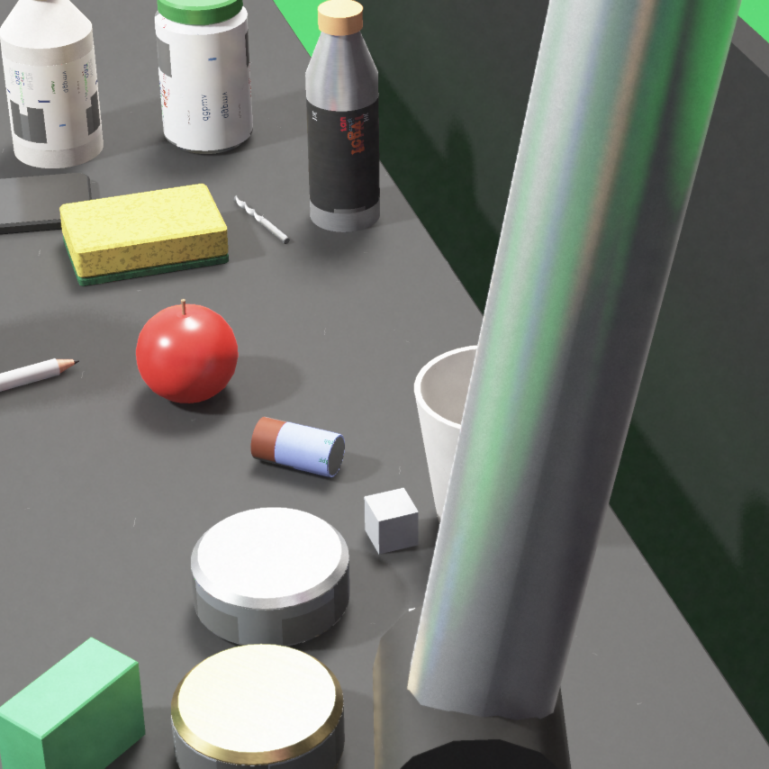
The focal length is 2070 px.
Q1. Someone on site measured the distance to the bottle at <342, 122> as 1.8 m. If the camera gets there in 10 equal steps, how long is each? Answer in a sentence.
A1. It works out to 0.18 m.

